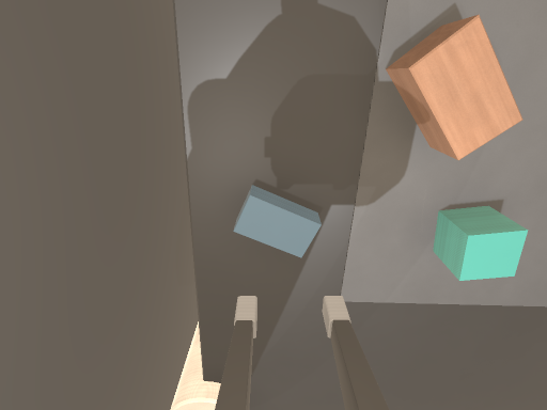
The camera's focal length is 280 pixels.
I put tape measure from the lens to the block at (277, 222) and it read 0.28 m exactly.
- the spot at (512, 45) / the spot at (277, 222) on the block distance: 0.252 m.
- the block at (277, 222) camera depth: 0.28 m.
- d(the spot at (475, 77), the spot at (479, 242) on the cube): 0.144 m.
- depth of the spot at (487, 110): 0.212 m.
